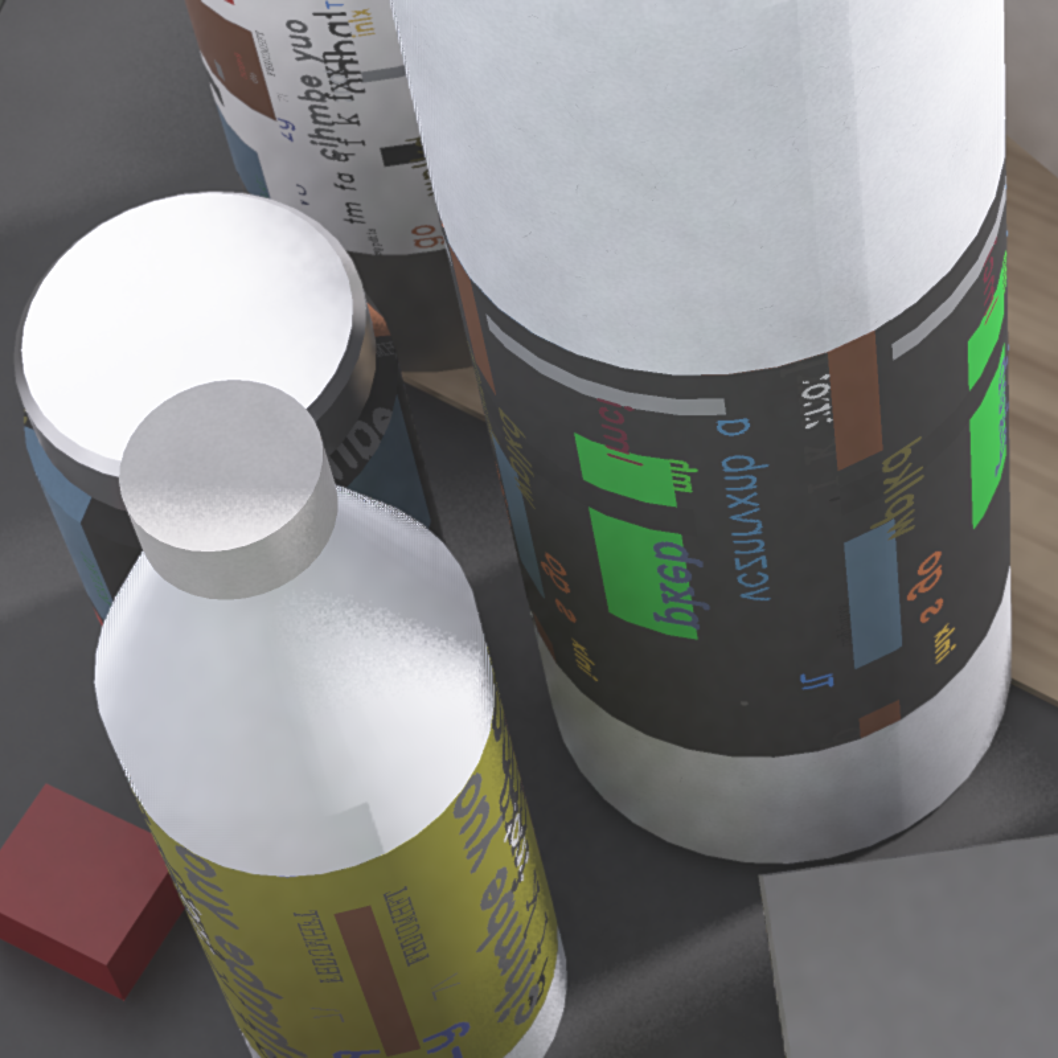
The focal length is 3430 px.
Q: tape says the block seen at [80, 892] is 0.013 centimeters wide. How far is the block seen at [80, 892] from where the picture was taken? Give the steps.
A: 0.013 centimeters can't be right, so I'll go by the picture.
Physical span ≈ 3.5 cm
Endpoints: (2, 849), (166, 931)
Span in the image = sqrt((166 - 2)^2 + (931 - 849)^2) = 183 px
Depth = focal length * physical span / span in the image = 3430 * 3.5 / 183 = 65.6 cm
